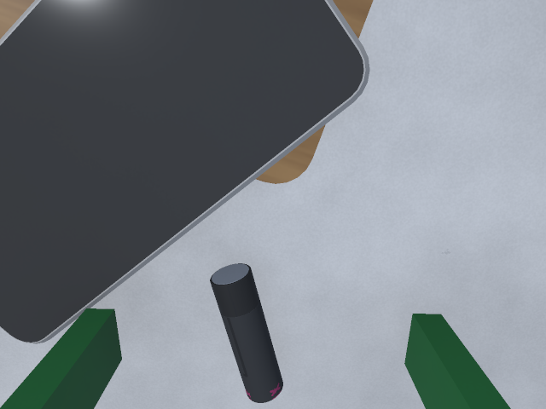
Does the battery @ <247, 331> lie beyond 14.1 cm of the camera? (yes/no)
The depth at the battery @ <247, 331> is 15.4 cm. yes
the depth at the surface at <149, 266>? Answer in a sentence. That's 16.6 cm.
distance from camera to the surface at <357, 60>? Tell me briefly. 12.4 cm.
